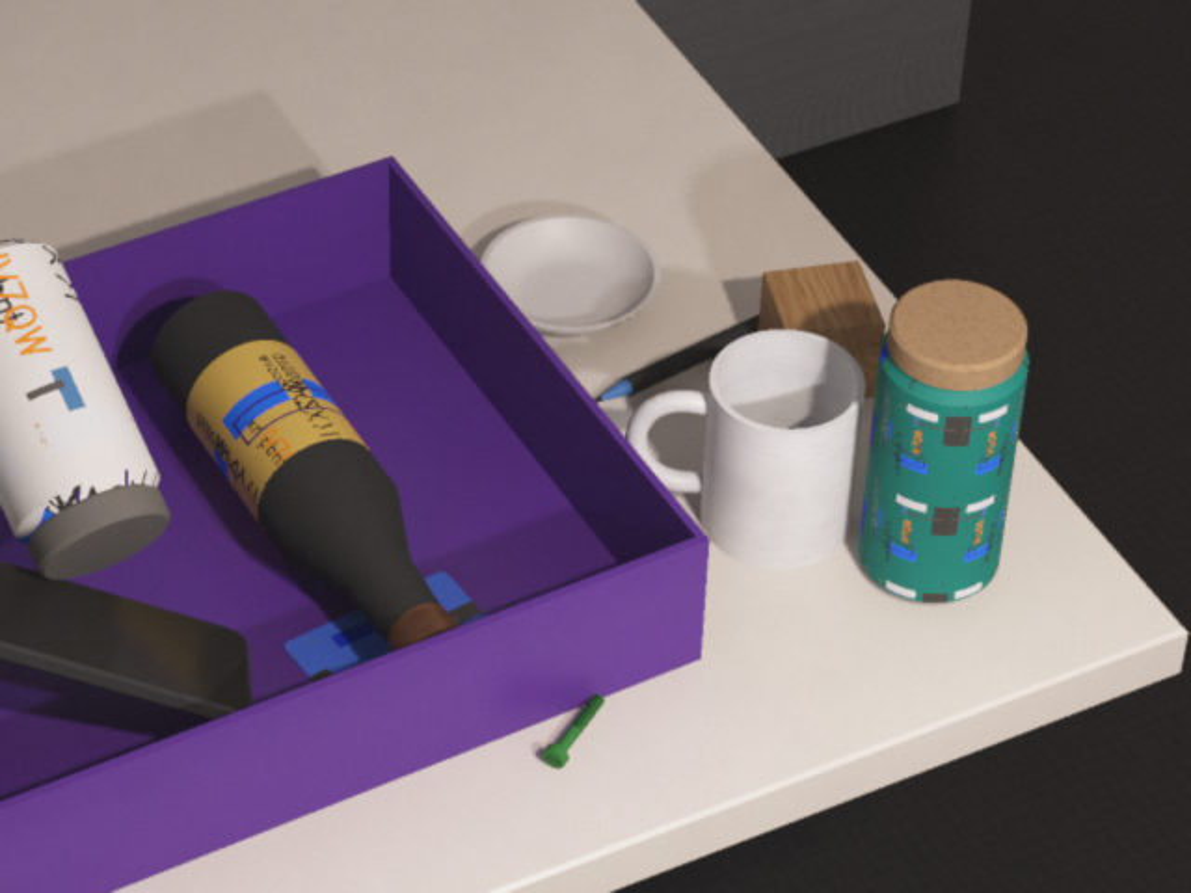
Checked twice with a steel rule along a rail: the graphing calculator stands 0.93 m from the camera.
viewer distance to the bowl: 1.82 m.
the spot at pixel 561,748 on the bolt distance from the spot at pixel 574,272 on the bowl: 0.33 m.
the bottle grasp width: 0.06 m.
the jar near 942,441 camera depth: 1.59 m.
